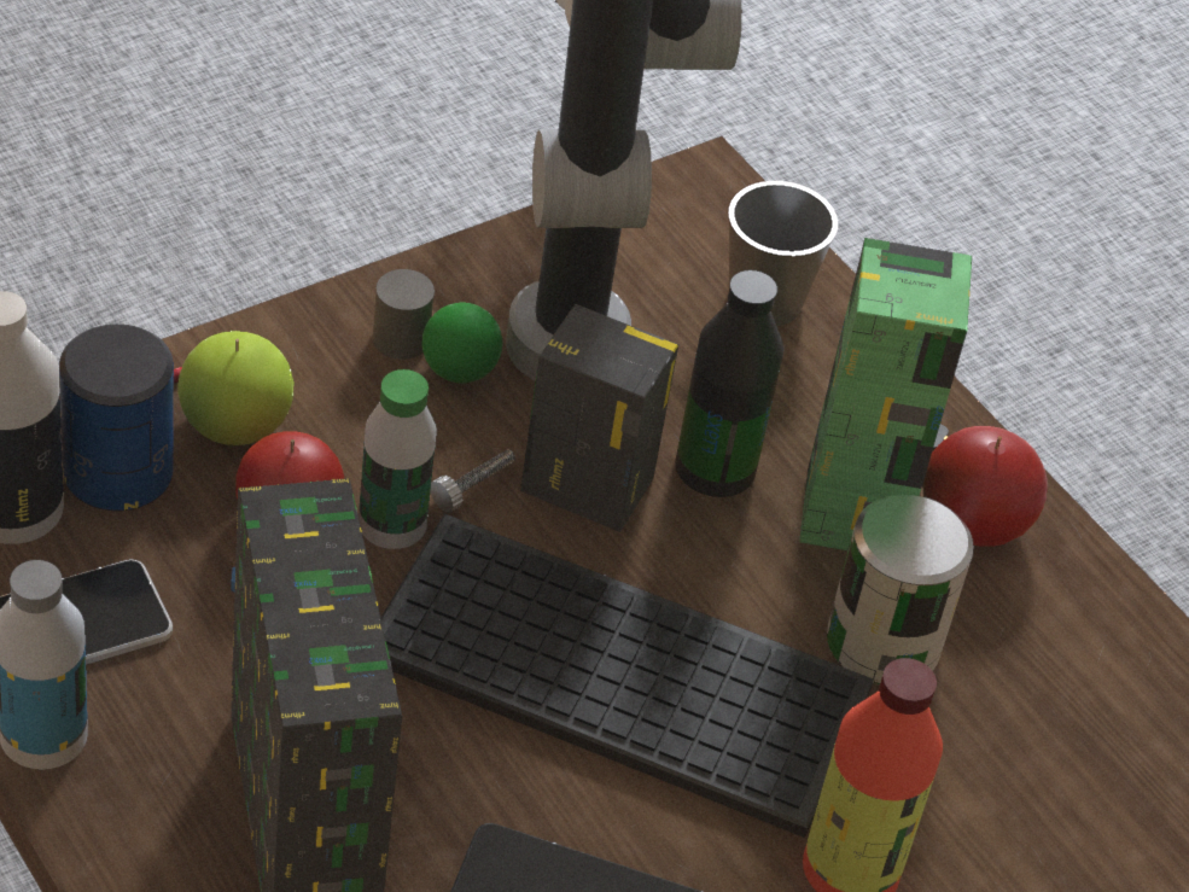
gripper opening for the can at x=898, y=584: 0.07 metres.
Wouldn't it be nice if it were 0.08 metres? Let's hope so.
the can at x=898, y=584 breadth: 0.07 metres.
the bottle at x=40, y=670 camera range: 1.68 metres.
